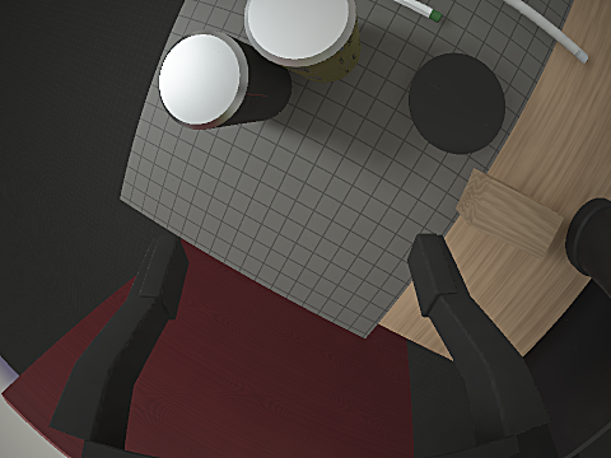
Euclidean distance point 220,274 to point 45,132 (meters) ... 1.516
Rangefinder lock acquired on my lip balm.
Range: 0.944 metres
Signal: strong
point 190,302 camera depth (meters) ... 0.518
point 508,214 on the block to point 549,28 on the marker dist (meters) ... 0.189
